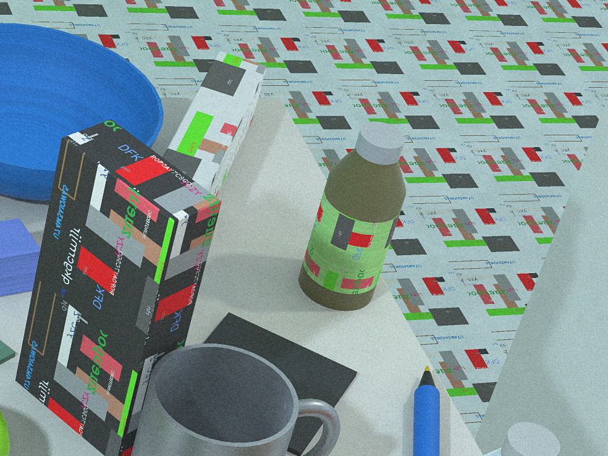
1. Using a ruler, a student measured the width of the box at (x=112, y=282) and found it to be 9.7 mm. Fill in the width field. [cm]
That 9.7 mm doesn't fit this picture. I'd estimate 9.7cm.
